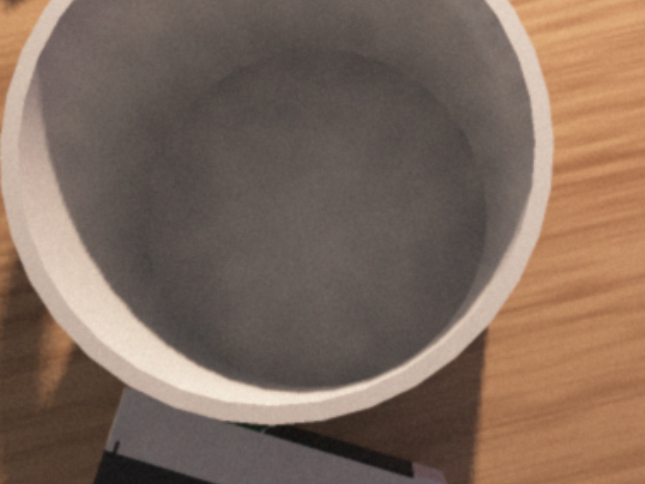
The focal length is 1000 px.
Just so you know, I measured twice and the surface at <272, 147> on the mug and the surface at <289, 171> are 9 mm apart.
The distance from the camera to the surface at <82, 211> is 240 mm.
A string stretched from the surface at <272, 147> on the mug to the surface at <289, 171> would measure 9 mm.
